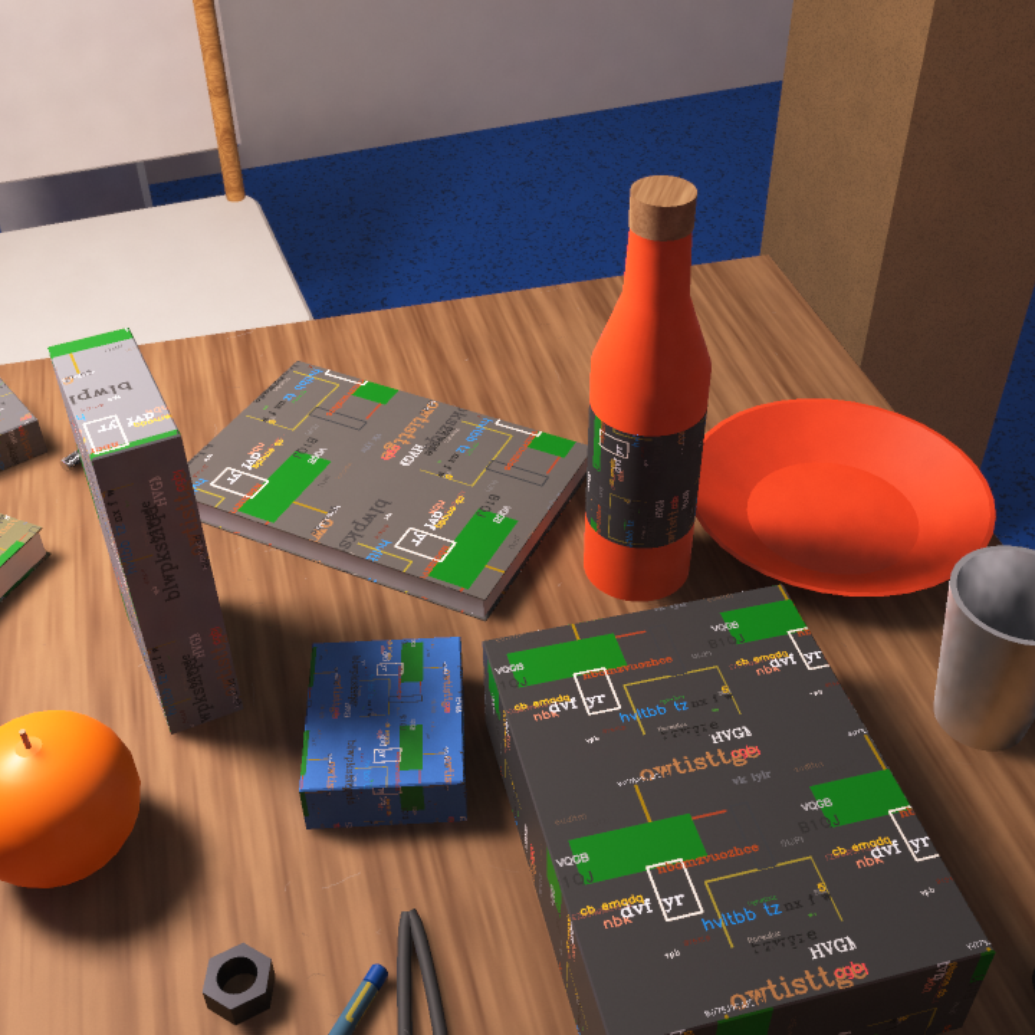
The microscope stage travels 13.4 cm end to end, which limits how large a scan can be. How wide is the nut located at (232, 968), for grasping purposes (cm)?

Somewhere near 2.9 cm.

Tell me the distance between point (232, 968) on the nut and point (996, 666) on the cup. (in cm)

The distance is about 36 cm.

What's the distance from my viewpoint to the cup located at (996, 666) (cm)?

I'd estimate 58.5 cm.

